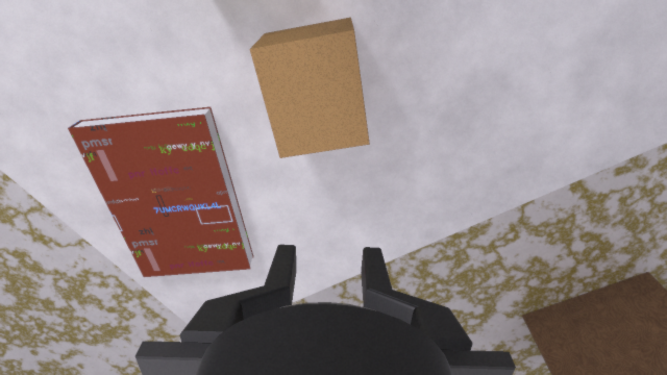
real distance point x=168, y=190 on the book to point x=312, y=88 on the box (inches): 10.2
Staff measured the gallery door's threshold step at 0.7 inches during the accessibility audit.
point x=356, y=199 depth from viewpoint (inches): 21
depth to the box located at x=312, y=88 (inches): 14.3
